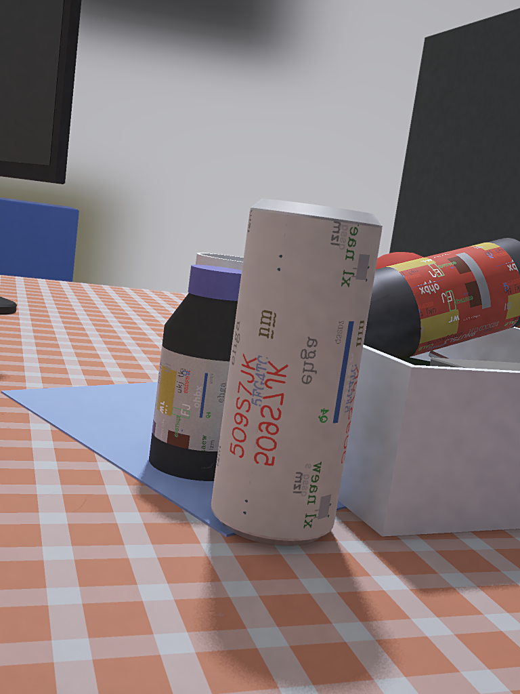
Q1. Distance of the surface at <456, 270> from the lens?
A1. The camera is separated from the surface at <456, 270> by 17.4 in.

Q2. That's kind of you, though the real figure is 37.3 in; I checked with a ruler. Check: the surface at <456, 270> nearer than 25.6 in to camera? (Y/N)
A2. N.

